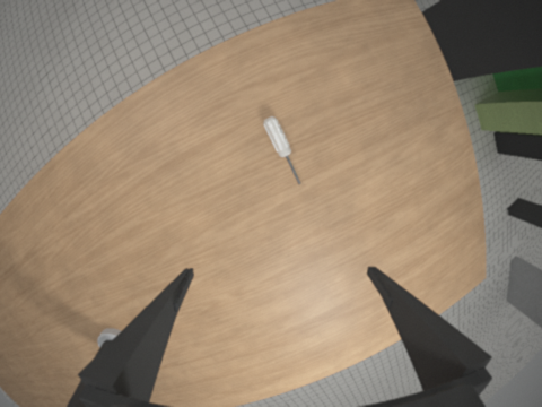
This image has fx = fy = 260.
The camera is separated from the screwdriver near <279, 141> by 0.334m.
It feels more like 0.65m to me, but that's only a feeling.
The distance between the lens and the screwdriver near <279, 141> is 0.334m.
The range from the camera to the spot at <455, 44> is 0.688m.
